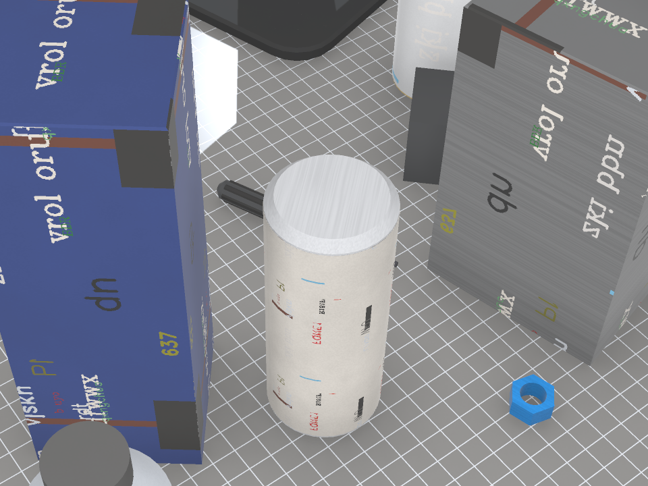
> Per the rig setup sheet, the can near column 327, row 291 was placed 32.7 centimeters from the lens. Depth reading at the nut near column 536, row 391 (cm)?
39.7 centimeters
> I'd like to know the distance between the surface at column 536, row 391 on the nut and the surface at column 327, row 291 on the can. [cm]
10.6 centimeters
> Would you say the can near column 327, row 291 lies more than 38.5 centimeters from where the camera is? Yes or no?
no
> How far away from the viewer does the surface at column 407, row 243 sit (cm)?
44.4 centimeters
